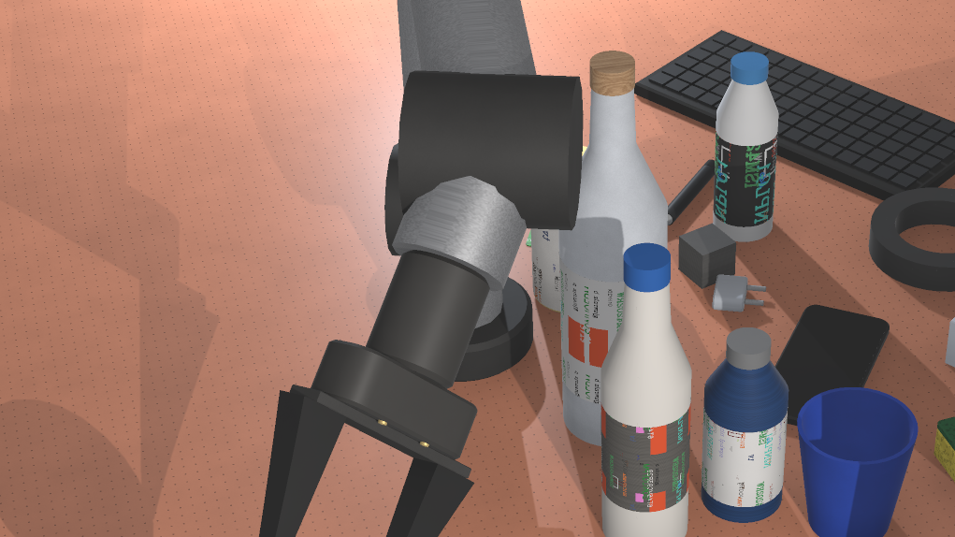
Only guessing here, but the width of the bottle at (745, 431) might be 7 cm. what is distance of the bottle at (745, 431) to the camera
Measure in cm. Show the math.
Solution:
Actual span: about 5.6 cm
Edges: (703, 423), (786, 427)
Span in pixels = sqrt((786 - 703)^2 + (427 - 423)^2) = 83 px
Focal length: about 2040 px
Distance = focal length * actual span / span in pixels = 2040 * 5.6 / 83 = 137.6 cm
